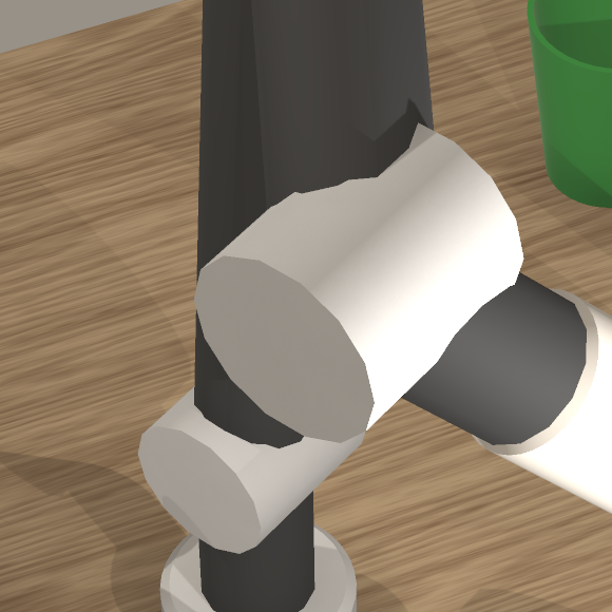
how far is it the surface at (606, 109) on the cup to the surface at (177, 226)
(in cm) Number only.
21
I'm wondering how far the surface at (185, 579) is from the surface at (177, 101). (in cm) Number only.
32.6
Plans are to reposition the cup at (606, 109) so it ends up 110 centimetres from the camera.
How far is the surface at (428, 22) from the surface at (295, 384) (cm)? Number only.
79.4
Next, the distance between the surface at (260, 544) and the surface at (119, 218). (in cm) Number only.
29.1
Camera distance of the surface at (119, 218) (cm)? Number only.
161.4
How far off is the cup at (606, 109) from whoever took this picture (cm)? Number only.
155.7
